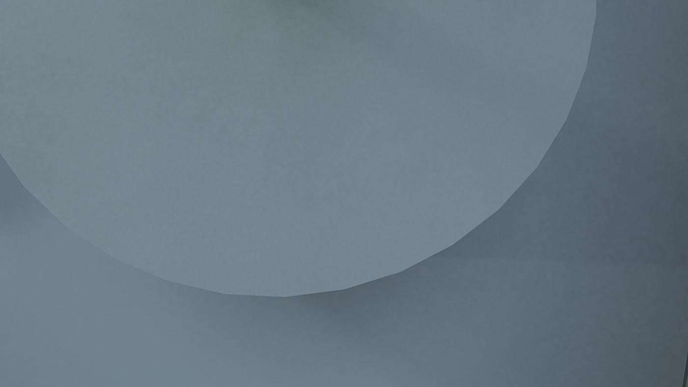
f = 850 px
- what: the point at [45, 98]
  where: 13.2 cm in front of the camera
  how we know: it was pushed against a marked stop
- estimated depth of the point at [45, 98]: 13.2 cm.
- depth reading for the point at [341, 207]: 13 cm.
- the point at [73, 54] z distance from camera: 13.3 cm.
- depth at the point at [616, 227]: 22.2 cm.
